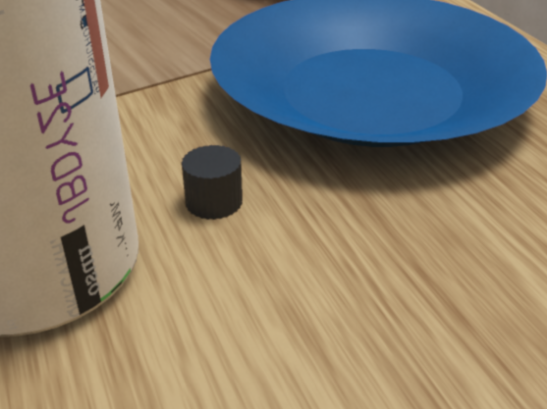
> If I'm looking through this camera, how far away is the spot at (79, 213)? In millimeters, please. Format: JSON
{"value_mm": 182}
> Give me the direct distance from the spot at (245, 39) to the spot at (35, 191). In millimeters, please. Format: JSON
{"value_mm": 170}
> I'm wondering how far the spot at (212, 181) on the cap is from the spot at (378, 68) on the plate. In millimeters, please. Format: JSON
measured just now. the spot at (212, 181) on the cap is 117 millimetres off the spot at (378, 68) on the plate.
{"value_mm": 117}
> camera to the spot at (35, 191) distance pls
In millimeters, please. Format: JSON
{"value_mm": 157}
